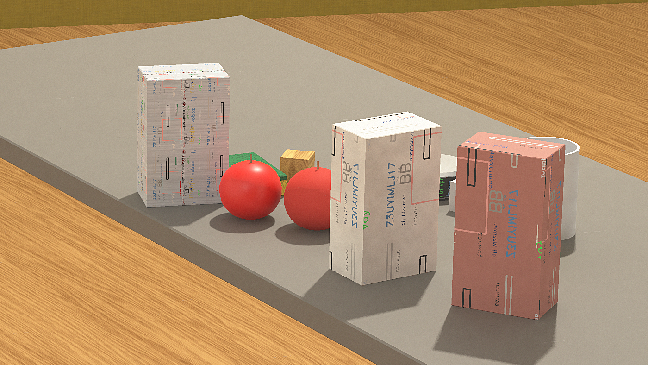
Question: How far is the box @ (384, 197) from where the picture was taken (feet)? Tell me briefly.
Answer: Close to 10.5 feet.

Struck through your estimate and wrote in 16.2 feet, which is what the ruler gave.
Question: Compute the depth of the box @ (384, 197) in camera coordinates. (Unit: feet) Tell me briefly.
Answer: That's 16.2 feet.

